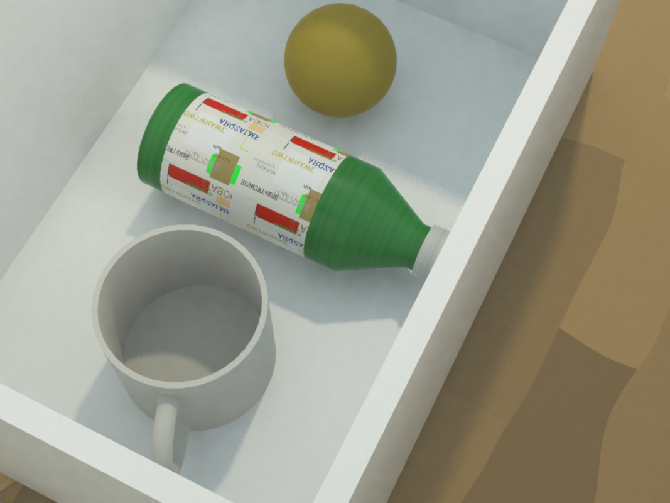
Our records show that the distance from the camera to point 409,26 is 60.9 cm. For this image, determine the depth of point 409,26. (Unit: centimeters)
60.9 cm.
